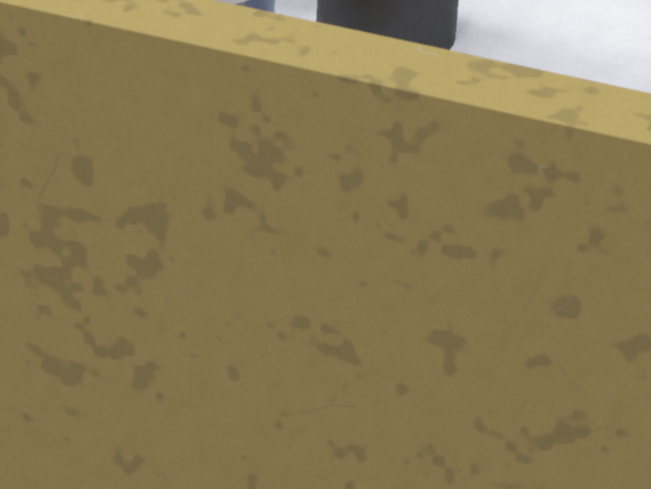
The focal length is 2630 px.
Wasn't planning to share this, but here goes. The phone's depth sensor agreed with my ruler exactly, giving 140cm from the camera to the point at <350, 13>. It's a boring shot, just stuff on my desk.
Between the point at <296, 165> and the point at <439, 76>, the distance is 3.6cm.
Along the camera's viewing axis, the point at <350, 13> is 140cm out.
